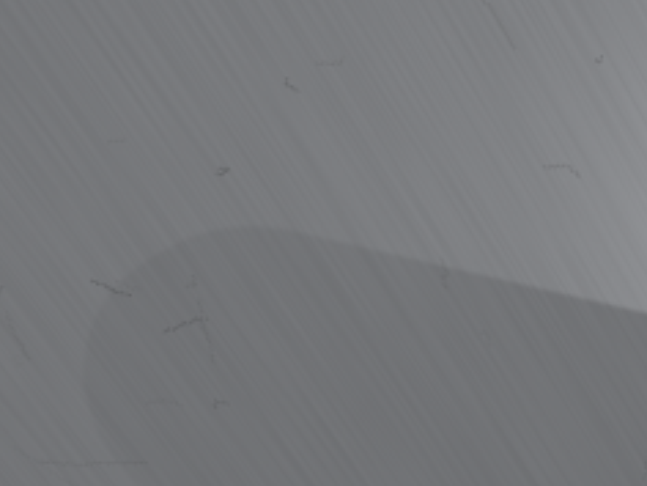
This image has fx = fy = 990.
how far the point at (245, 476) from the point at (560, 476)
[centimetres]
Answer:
7.6 cm
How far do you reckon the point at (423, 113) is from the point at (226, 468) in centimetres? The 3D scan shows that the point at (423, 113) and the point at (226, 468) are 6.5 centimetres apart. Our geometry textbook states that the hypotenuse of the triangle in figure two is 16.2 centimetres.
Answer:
6.5 cm
